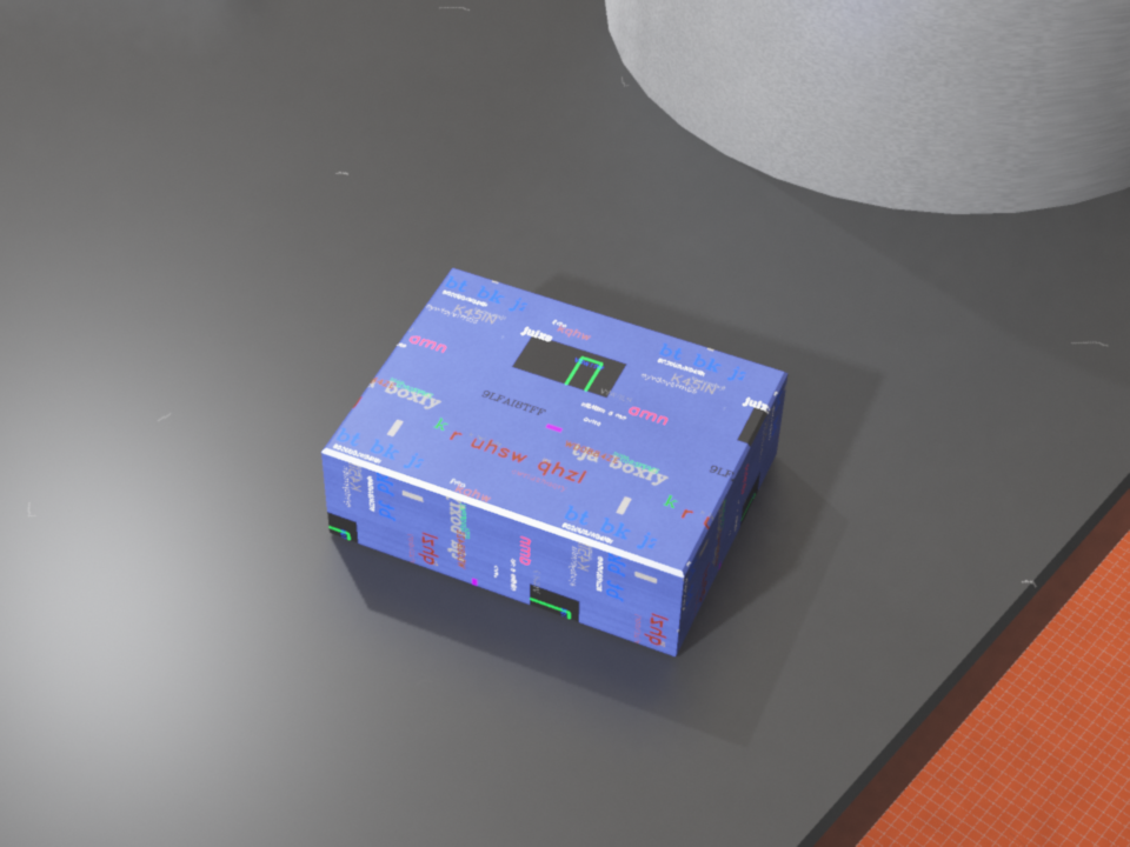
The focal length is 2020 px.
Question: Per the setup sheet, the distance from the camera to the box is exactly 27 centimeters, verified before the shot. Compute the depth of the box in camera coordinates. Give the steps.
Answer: Depth = 27.0 cm (your figure)
There's nothing to calculate: the depth is 27.0 cm.
